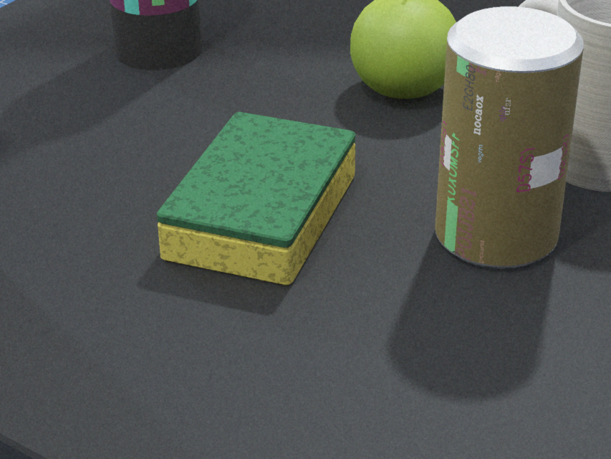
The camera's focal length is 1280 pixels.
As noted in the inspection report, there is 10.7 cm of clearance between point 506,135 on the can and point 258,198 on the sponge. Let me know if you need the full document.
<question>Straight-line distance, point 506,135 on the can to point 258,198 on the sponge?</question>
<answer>10.7 cm</answer>
